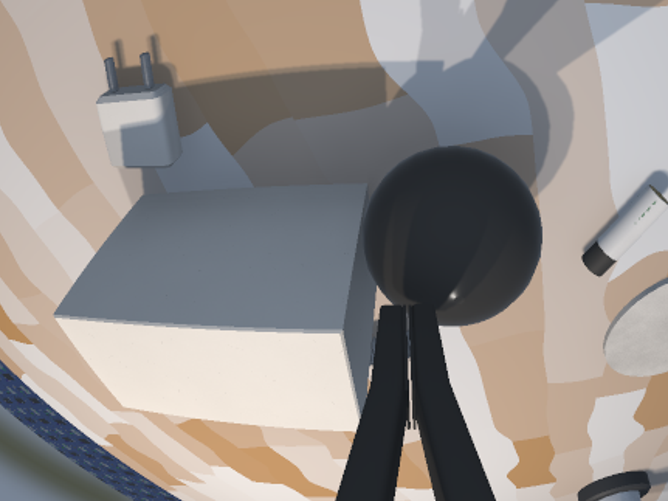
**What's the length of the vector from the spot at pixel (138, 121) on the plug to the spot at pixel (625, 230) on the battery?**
217mm

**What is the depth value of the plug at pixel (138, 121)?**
165mm

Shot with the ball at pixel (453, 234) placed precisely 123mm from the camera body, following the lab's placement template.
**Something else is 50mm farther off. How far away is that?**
173mm

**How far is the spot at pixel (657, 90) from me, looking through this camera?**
132mm

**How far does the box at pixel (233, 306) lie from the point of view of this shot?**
135mm

